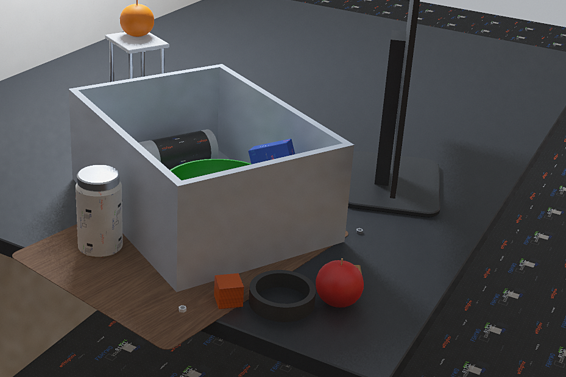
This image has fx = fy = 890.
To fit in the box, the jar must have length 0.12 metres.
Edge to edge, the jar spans 0.07 metres.
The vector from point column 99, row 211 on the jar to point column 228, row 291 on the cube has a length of 0.23 metres.
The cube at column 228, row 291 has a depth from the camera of 1.22 metres.
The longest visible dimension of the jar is 0.14 metres.
